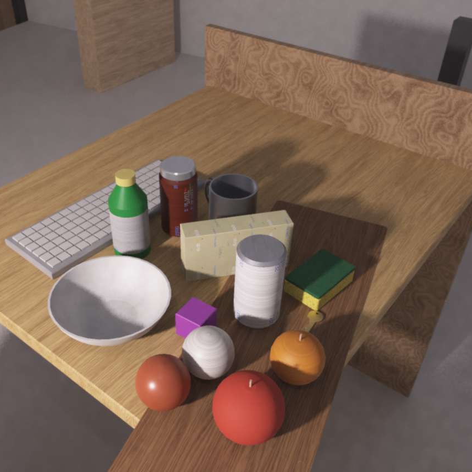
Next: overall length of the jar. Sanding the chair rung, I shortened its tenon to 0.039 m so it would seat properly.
about 0.135 m

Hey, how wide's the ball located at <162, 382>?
about 0.064 m

